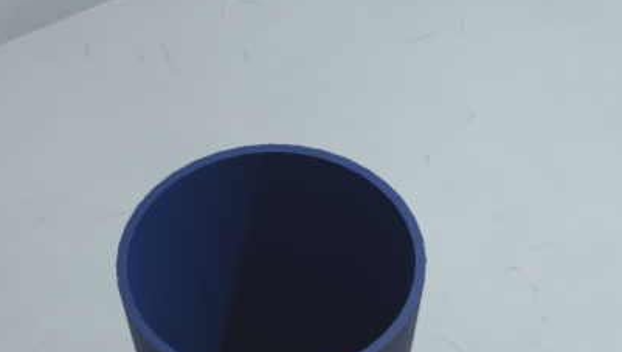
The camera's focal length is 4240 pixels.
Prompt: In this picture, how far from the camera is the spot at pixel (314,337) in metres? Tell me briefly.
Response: The camera sees the spot at pixel (314,337) at a depth of 1.278m.

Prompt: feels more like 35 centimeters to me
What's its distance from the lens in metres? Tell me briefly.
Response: In camera coordinates, the spot at pixel (314,337) has a depth of 1.278m.

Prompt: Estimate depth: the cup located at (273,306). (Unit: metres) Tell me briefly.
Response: The z-distance from the camera to the cup located at (273,306) is 1.272m.

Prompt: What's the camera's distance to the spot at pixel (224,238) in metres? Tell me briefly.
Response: The range from the camera to the spot at pixel (224,238) is 1.248m.

